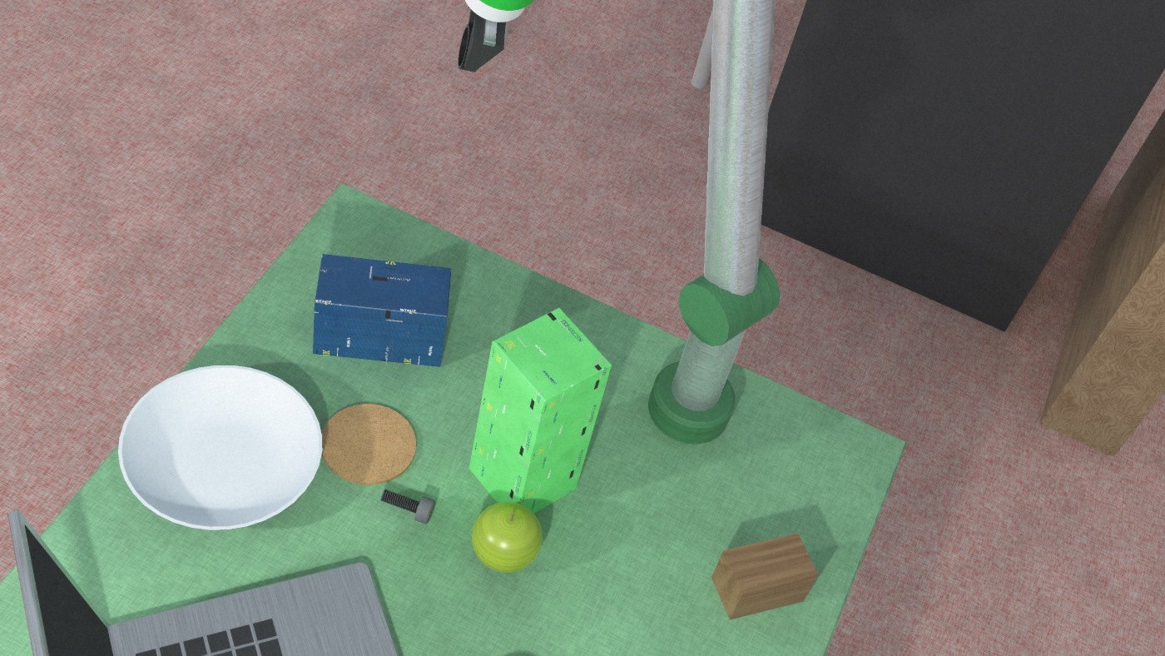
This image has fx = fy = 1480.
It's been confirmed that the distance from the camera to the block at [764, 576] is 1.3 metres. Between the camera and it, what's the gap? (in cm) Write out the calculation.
Depth = 130.0 cm (from the question)
So the depth is 130.0 cm.
